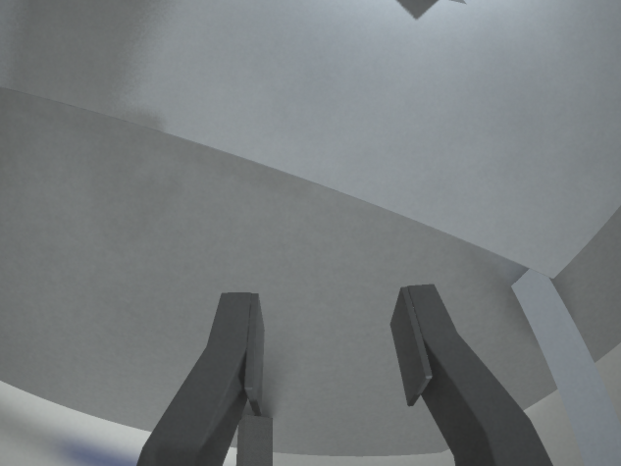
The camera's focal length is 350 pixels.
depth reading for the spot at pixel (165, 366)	2.252 meters
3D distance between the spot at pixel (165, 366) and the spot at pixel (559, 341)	2.488 meters
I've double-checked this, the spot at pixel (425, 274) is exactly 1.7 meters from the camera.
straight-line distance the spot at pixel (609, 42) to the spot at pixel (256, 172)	1.191 meters
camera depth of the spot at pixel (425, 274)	1.7 meters
